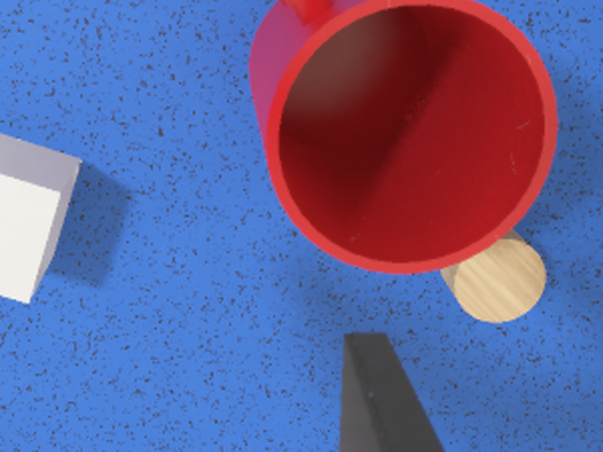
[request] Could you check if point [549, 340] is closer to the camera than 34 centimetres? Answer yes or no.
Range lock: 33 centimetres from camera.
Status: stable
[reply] yes
